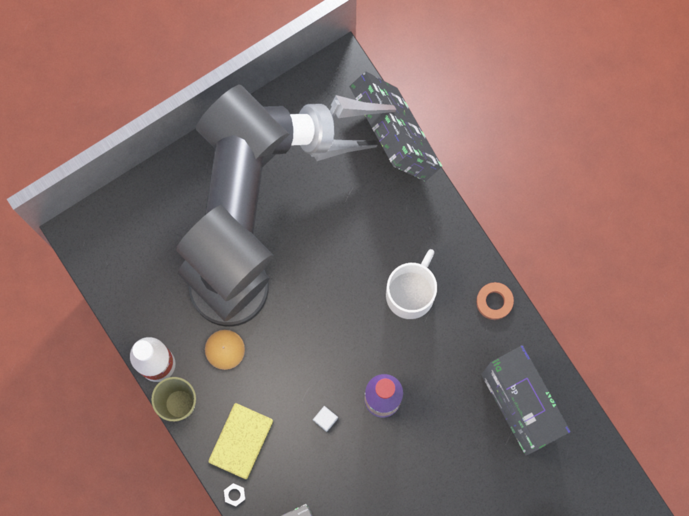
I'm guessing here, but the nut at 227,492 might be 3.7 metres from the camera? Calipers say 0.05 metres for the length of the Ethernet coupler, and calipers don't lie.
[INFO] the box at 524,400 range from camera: 2.93 metres
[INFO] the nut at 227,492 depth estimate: 3.11 metres
